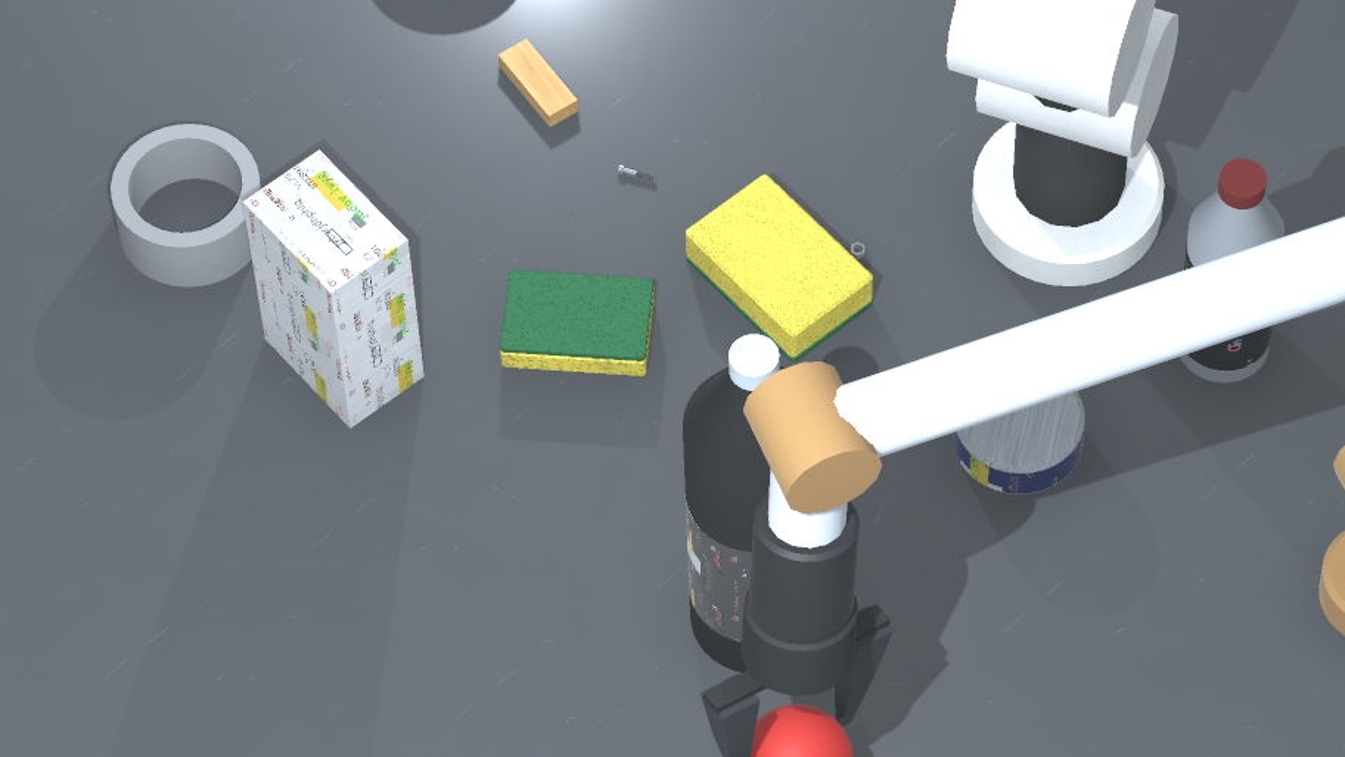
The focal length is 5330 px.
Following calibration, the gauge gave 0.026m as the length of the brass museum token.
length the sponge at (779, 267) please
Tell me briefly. Looks like 0.12m.
